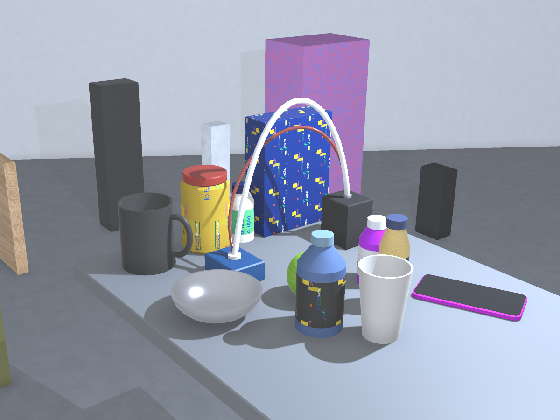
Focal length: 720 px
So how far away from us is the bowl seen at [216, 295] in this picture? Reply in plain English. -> Looks like 106.5 centimeters.
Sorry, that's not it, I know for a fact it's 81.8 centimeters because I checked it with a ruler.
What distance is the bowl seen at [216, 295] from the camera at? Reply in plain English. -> The depth is 81.8 centimeters.
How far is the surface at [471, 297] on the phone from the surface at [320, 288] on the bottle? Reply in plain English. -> I get 20.3 centimeters.
